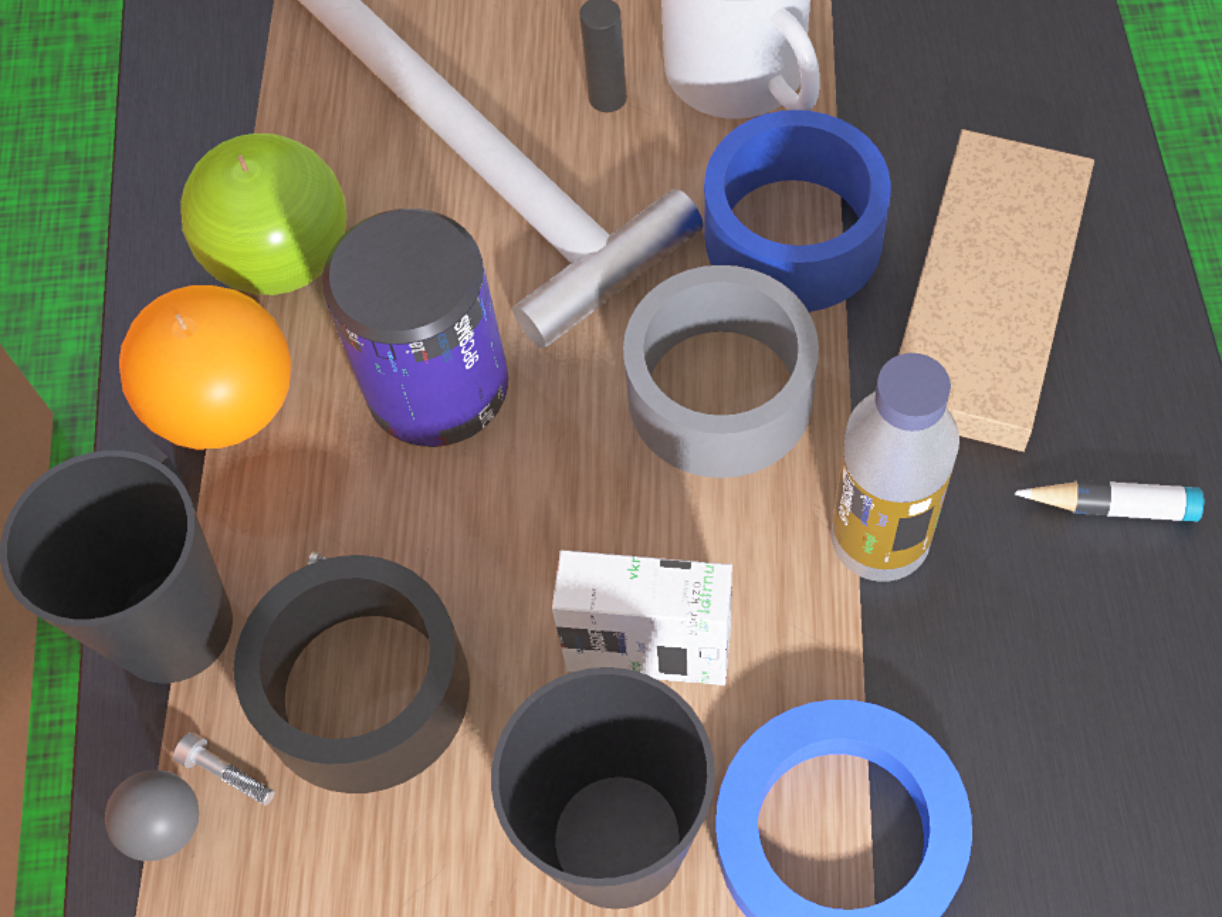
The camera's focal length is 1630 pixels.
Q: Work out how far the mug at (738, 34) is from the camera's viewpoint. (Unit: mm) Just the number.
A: 859
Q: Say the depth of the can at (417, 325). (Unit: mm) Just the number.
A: 733
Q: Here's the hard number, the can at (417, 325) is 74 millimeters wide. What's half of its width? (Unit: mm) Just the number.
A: 37
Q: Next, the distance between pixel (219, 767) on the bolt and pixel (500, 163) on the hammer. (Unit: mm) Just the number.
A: 365
